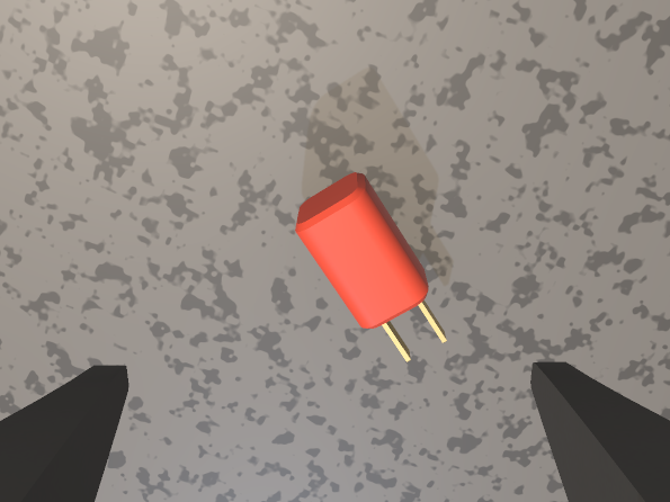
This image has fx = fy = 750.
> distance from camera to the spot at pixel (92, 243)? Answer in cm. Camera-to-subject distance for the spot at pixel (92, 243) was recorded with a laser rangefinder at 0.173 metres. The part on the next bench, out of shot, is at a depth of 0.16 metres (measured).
17.3 cm
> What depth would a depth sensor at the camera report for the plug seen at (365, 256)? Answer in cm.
about 15.3 cm
